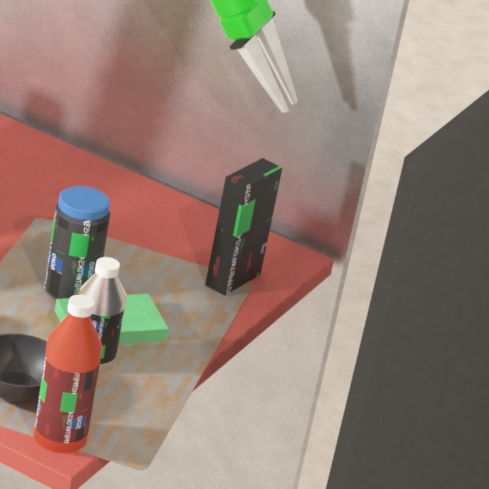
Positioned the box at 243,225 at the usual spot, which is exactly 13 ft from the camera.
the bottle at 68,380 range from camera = 11.3 ft
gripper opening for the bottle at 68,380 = 0.3 ft
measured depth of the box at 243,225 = 13 ft
